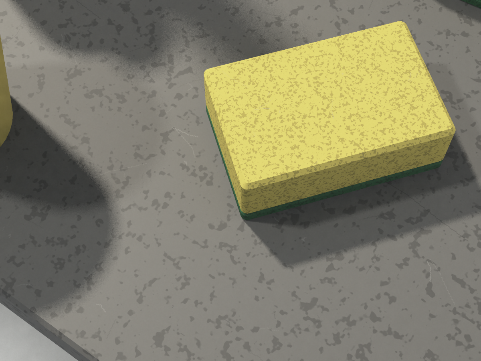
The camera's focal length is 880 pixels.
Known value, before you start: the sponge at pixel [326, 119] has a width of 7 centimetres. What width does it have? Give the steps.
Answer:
Physical size ≈ 7.0 cm, as given
No estimate is needed, so the answer is 7.0 cm.
